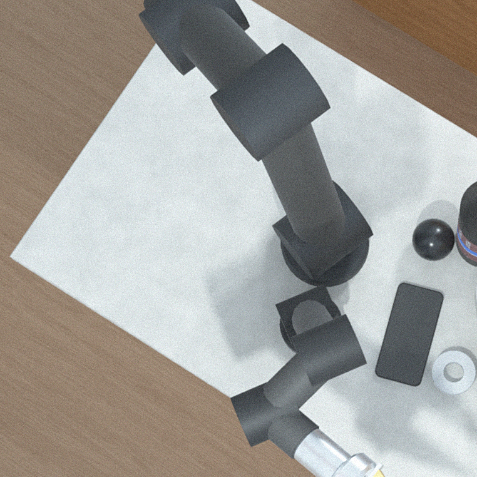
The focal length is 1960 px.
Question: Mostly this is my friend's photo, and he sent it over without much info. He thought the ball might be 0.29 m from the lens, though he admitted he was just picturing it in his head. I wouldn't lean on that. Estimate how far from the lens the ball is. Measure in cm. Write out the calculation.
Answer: Actual size ~ 6.5 cm
Edge pixels: (412, 239), (454, 239)
Size in the image = 454 - 412 = 42 px
Depth = focal length * actual size / size in the image = 1960 * 6.5 / 42 = 303.3 cm
